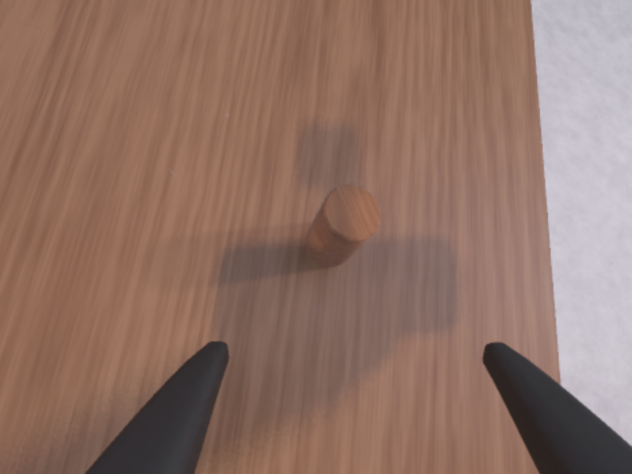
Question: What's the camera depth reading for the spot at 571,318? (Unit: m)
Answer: 1.232 m.

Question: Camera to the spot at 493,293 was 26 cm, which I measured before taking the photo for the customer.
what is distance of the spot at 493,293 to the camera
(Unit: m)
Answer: 0.26 m.

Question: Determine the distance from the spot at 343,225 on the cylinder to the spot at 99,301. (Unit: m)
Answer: 0.128 m.

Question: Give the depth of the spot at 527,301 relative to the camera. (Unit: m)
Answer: 0.263 m.

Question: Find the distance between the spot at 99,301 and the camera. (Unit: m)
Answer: 0.21 m.

